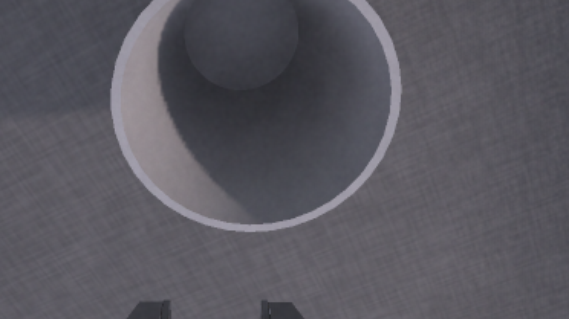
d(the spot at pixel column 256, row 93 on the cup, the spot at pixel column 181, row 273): 0.132 meters
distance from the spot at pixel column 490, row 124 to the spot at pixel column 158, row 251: 0.205 meters
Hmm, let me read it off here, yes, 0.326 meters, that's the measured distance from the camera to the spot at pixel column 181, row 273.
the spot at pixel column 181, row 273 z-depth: 0.326 meters
